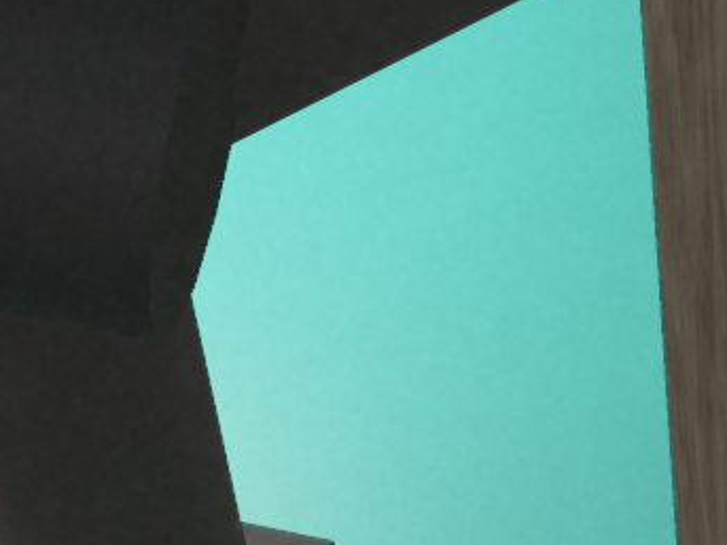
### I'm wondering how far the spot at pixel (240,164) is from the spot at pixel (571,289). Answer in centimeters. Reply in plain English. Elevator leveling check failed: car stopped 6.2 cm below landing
A straight line from the spot at pixel (571,289) to the spot at pixel (240,164) would be 15.4 cm long.

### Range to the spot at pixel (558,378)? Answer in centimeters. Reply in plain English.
In camera coordinates, the spot at pixel (558,378) has a depth of 163.3 cm.

